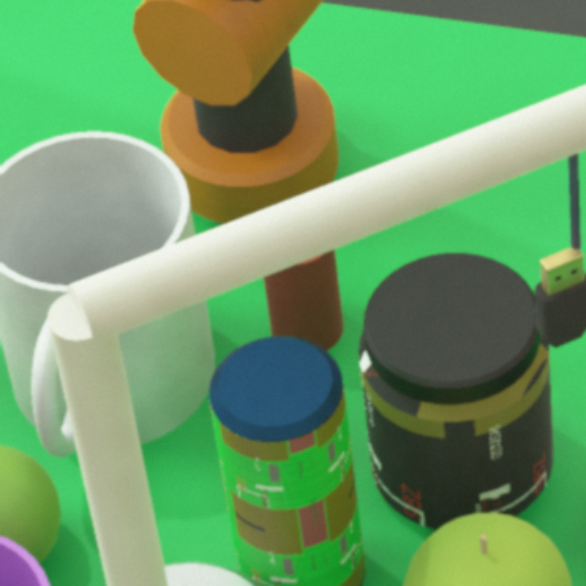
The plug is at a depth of 36.6 inches.
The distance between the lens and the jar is 50.9 inches.
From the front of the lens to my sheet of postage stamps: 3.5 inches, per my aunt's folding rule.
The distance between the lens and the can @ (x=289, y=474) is 49.4 inches.
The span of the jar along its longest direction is 4.4 inches.
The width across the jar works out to 3.1 inches.
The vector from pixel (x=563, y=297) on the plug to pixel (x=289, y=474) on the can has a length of 14 inches.
